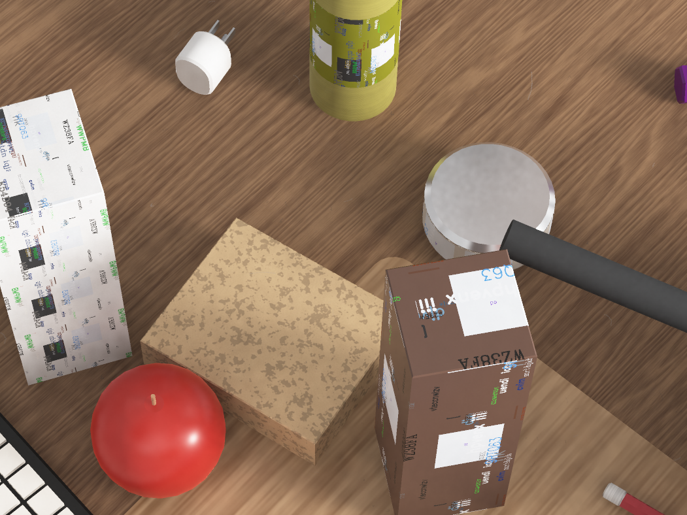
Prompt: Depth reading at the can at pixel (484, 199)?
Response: approx. 126.8 centimetres

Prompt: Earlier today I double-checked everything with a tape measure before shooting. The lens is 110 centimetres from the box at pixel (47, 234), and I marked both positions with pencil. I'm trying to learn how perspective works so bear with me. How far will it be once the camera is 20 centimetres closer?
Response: 90 centimetres

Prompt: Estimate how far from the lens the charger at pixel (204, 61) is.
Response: approx. 132.9 centimetres

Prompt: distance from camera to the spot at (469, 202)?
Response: approx. 127.7 centimetres

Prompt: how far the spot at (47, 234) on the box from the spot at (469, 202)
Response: approx. 30.7 centimetres

